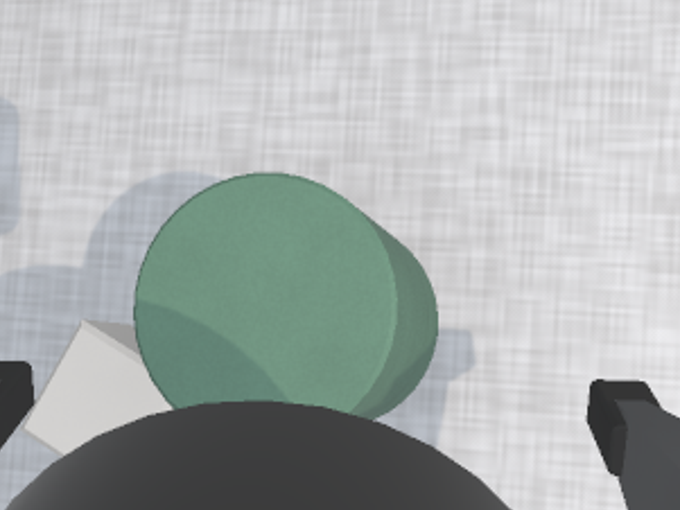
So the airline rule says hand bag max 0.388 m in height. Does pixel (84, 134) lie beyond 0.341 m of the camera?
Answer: no
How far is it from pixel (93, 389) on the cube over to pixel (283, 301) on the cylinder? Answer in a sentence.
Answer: Taking depth into account, pixel (93, 389) on the cube and pixel (283, 301) on the cylinder are 0.067 m apart.
